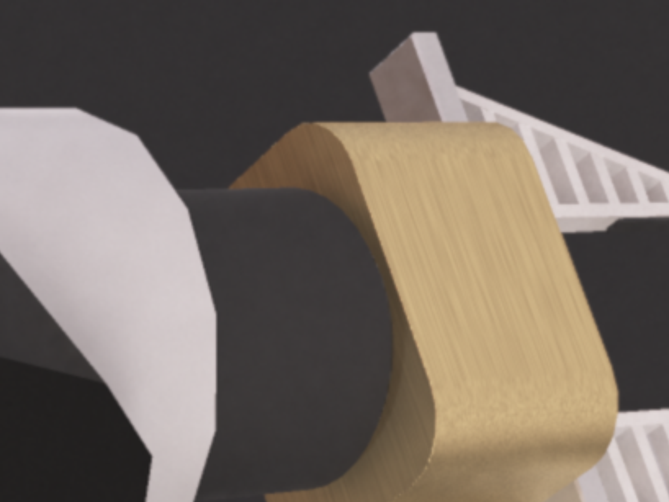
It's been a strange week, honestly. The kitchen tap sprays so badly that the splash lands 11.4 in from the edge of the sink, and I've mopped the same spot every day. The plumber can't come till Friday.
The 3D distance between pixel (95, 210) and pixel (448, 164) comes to 3.3 in.
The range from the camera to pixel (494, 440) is 19.3 in.
